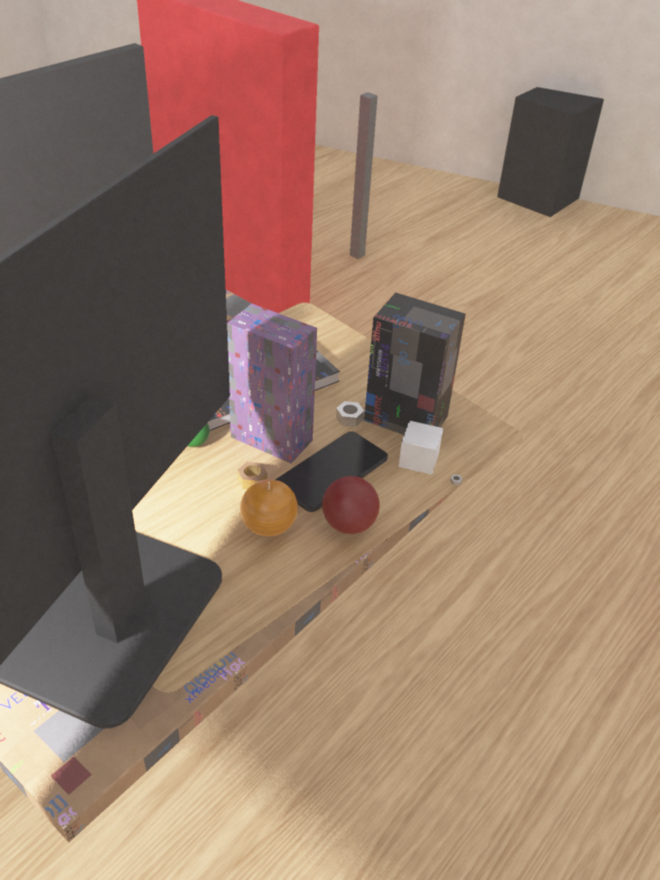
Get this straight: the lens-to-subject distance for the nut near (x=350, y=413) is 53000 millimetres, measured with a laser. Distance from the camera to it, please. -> I think there's been a mix-up: it looks like 1162 millimetres, not 53000 millimetres.
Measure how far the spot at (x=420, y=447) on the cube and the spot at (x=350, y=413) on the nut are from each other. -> ~143 millimetres
